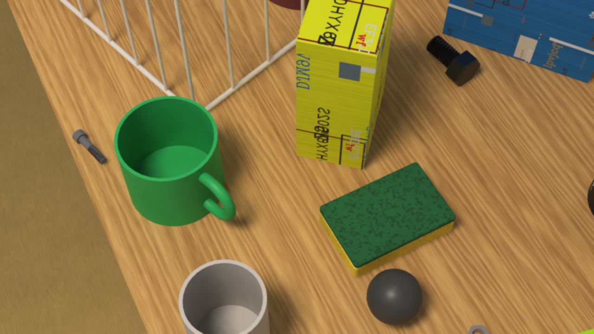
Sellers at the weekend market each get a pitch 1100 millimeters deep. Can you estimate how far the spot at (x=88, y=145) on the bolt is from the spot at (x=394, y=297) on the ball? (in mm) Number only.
327
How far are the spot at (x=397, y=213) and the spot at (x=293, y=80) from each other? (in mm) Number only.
194
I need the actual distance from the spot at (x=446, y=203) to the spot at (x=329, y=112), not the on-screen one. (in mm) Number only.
132
